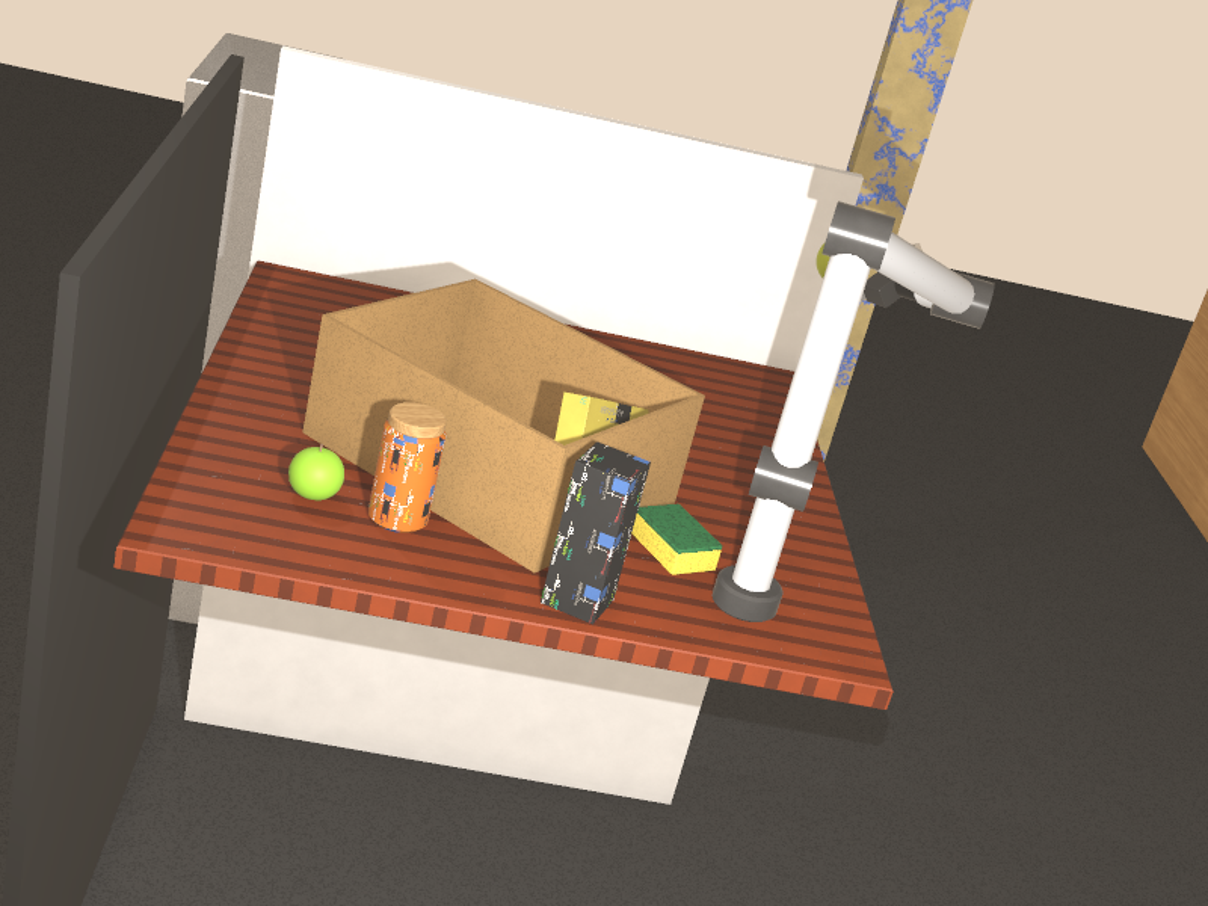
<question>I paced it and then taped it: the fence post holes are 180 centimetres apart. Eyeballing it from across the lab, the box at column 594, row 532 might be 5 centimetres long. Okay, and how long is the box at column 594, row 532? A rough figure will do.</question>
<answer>20 centimetres</answer>
